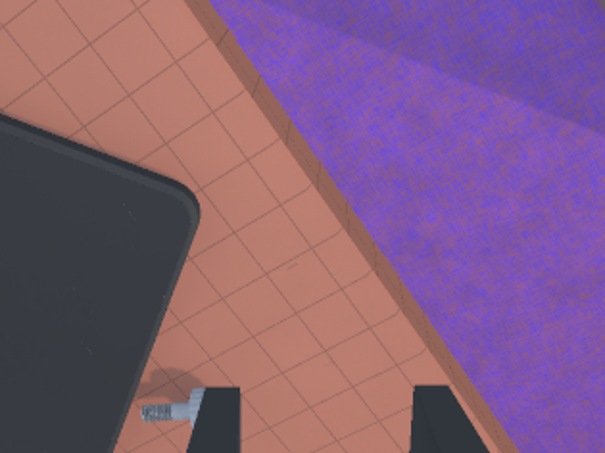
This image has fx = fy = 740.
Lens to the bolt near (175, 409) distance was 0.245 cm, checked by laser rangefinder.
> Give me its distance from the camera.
Roughly 0.245 m. The 0.245 cm figure must have the wrong number or unit.
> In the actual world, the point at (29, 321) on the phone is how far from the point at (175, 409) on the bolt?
about 0.056 m
